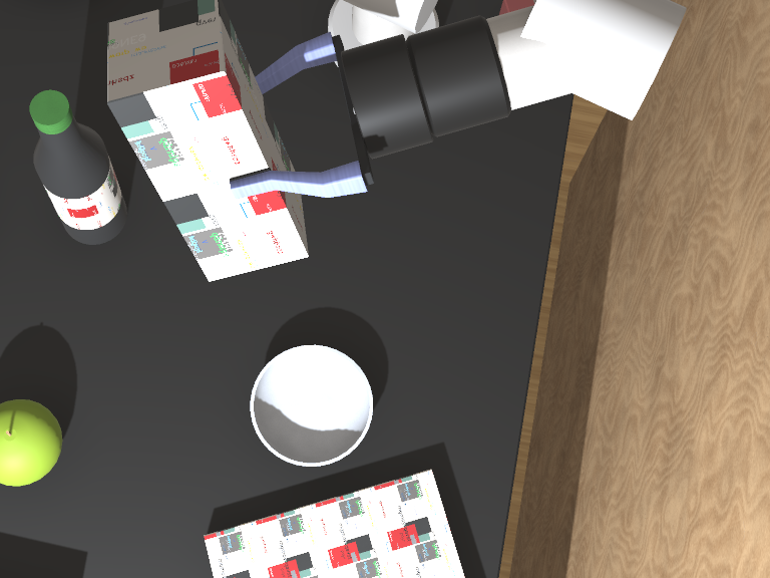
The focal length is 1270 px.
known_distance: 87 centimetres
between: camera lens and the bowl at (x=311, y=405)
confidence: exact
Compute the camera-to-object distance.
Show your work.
Distance: about 87.0 cm, as given
There's nothing to calculate: the depth is 87.0 cm.
